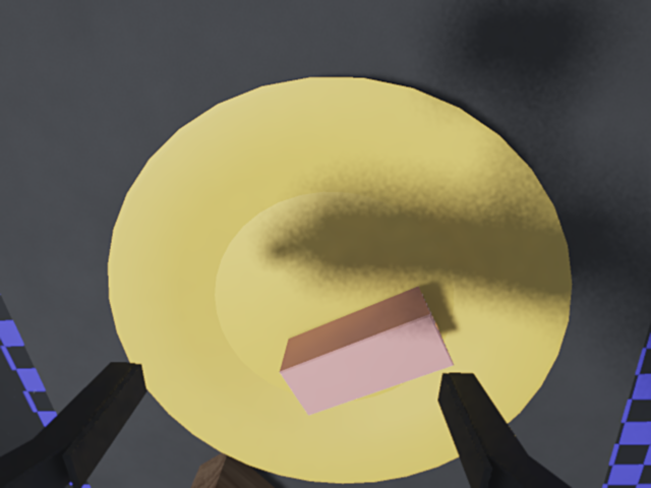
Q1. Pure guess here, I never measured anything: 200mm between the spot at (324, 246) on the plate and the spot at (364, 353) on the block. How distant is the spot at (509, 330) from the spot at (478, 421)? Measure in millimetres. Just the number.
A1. 114

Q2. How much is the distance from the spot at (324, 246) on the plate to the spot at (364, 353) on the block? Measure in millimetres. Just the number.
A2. 60

